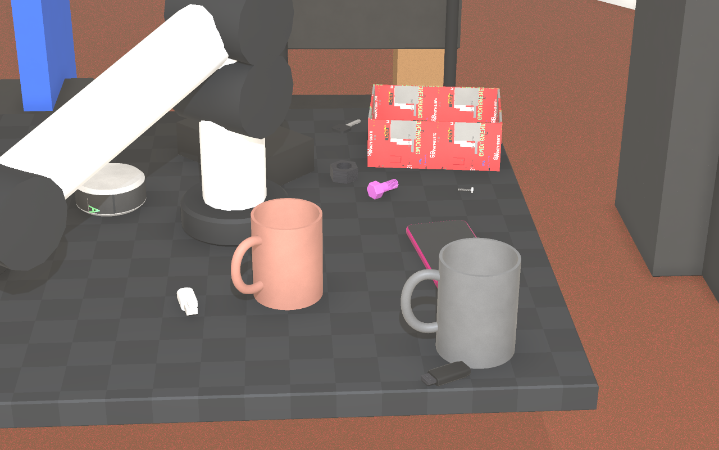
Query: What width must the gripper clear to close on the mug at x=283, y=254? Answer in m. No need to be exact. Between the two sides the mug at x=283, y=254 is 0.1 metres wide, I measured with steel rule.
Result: 0.1 metres.
